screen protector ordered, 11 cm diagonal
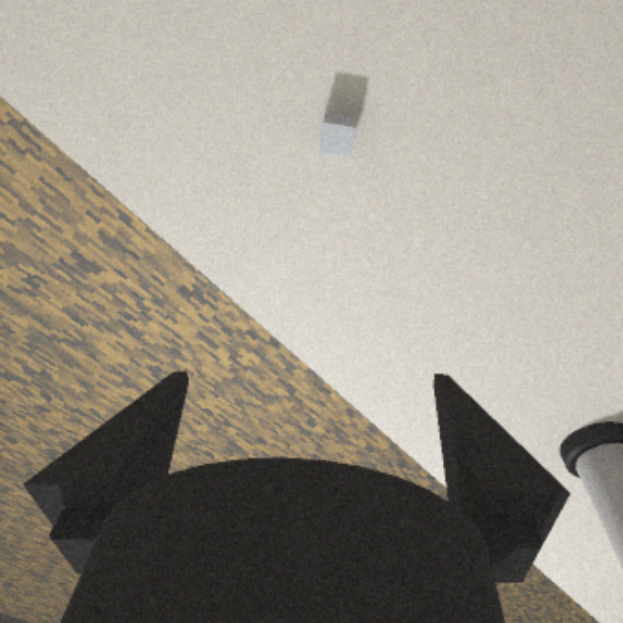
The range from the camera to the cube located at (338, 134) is 27.7 cm.
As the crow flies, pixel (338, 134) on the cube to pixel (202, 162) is 11.2 cm.
